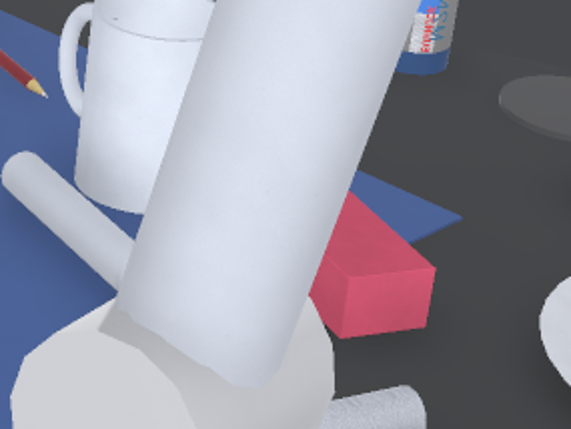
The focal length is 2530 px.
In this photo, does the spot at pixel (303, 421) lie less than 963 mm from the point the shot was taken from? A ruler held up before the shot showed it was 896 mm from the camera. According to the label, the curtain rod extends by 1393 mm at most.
Yes
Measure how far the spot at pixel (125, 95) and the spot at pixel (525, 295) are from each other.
Roughly 238 mm
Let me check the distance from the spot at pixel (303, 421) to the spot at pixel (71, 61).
Roughly 563 mm
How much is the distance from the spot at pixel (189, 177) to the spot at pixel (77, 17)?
Roughly 598 mm
